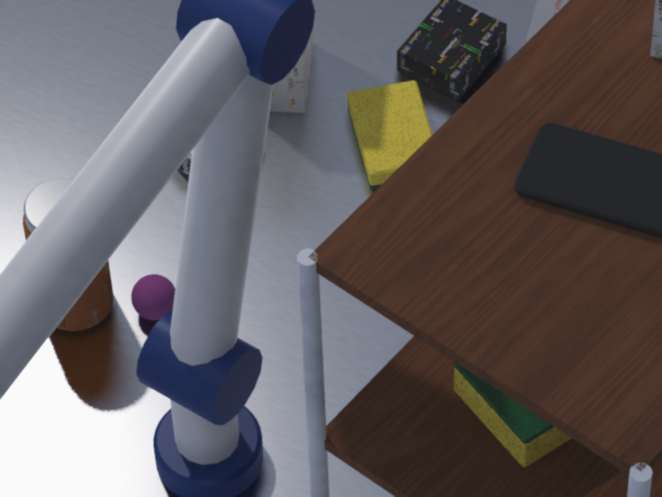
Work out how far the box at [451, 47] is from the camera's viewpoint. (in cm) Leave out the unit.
285
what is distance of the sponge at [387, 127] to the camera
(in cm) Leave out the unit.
279
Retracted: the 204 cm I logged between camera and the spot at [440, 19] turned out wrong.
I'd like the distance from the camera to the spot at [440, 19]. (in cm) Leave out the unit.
287
